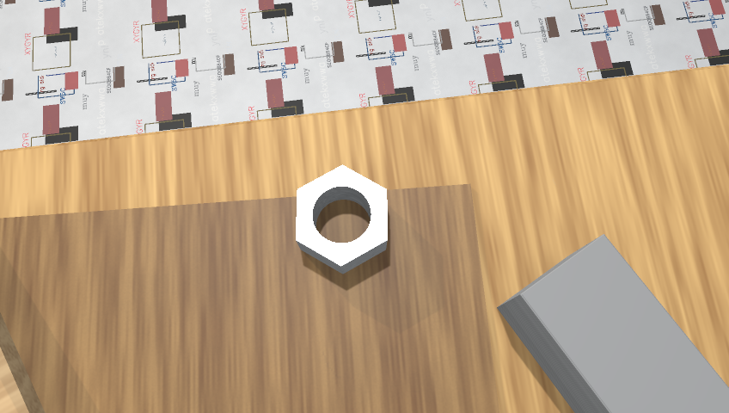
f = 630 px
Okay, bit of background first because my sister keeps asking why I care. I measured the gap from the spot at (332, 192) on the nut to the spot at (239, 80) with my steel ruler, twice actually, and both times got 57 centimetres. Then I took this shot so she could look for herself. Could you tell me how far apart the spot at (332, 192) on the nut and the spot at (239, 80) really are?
57 centimetres

